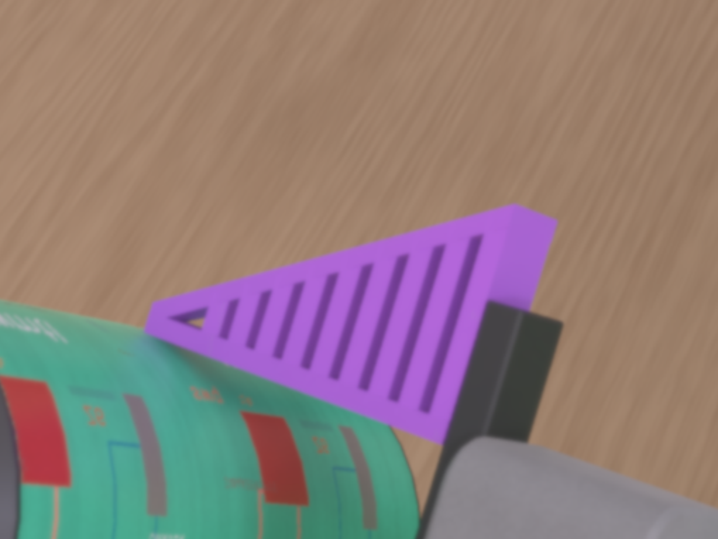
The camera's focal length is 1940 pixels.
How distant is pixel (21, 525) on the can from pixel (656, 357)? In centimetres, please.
147.7 cm
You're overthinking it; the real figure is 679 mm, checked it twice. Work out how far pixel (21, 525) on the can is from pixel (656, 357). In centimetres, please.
67.9 cm
